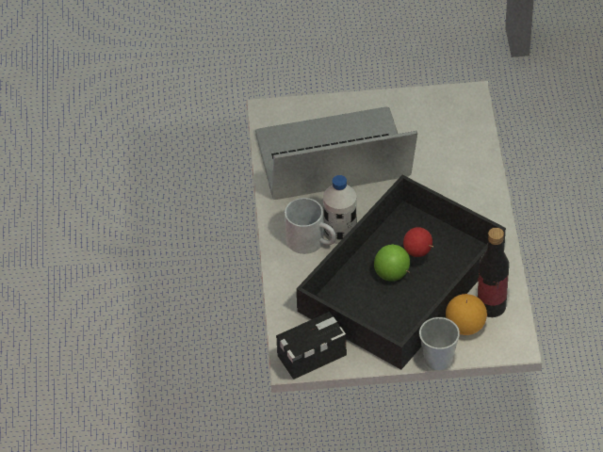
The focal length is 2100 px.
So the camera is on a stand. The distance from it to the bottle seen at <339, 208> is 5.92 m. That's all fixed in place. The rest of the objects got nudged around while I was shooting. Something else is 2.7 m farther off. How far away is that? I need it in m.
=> 8.62 m
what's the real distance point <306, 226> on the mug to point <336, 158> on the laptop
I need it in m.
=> 0.22 m
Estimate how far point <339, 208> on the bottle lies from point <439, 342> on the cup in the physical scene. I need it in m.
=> 0.48 m
